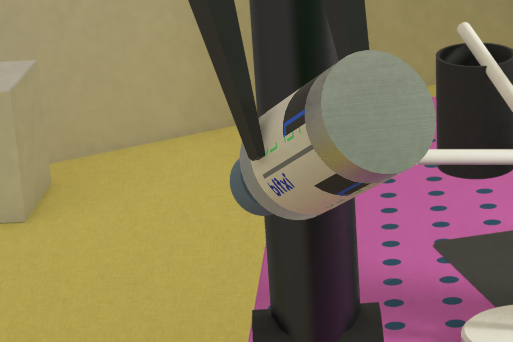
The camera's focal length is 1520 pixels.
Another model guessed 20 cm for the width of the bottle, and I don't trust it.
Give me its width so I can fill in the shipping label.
4.9 cm.

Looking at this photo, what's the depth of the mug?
136.8 cm.

